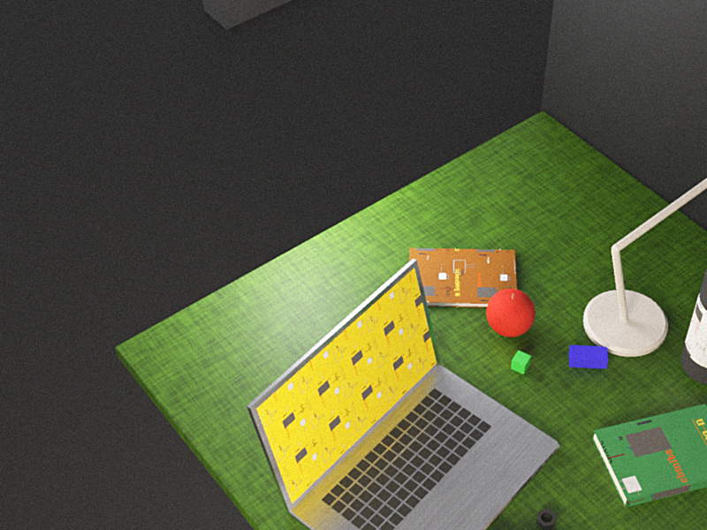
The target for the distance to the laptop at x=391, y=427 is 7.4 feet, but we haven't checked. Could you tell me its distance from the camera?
5.9 feet.
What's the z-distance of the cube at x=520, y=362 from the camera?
6.1 feet.
